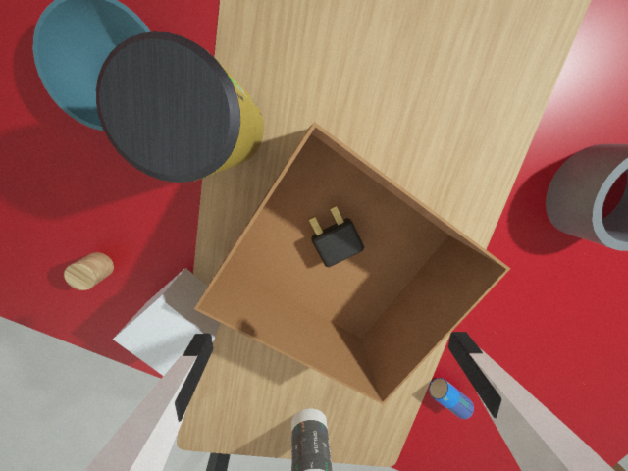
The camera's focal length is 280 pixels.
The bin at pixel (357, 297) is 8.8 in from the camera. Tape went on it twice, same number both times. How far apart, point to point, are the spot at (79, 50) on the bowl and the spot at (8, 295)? 7.1 in
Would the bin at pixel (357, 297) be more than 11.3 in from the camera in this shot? Nope
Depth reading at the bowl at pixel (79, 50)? 6.2 in
